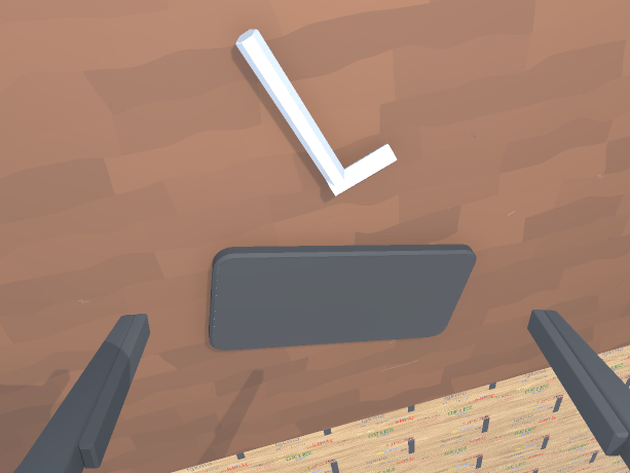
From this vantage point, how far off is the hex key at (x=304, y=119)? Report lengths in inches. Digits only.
8.1

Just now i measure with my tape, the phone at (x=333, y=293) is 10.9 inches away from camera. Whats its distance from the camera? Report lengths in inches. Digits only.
10.9

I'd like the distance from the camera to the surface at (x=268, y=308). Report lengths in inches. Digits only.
10.8

